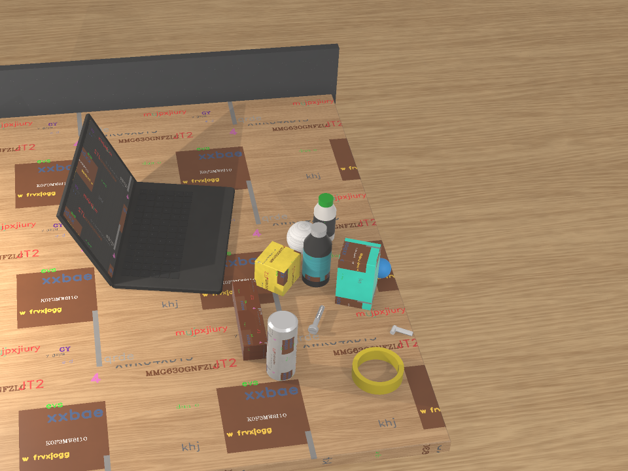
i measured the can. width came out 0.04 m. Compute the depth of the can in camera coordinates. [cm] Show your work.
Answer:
Actual size ≈ 4.0 cm (given)
Edges: (266, 345), (296, 346)
Size in pixels = sqrt((296 - 266)^2 + (346 - 345)^2) = 30 px
Focal length ≈ 1210 px
Depth = focal length * actual size / size in pixels = 1210 * 4.0 / 30 = 161.3 cm
